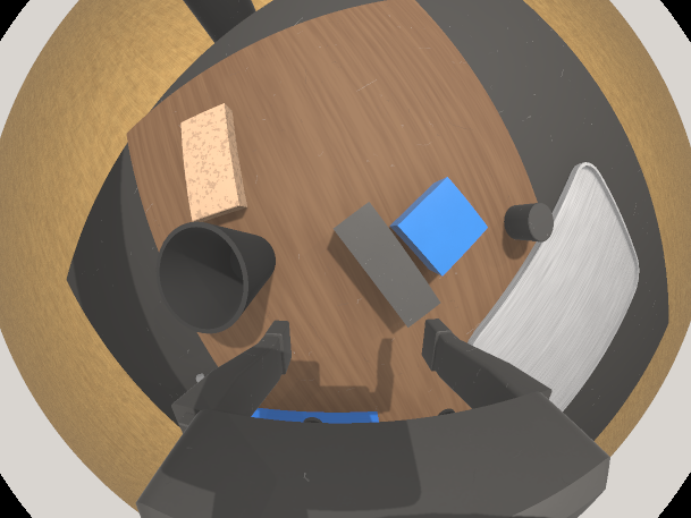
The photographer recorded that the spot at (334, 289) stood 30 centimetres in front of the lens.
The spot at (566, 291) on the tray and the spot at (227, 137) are 54 centimetres apart.
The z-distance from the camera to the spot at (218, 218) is 29 centimetres.
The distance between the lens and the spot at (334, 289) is 30 centimetres.
